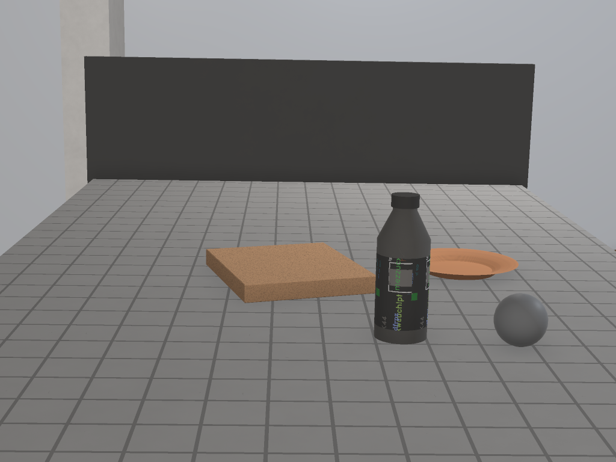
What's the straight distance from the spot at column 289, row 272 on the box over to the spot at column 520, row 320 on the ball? 340 mm
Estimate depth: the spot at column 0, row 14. 4323 mm
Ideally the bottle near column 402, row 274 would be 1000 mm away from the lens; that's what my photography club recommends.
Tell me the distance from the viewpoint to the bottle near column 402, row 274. 1059 mm
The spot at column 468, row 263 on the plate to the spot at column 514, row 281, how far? 92 mm
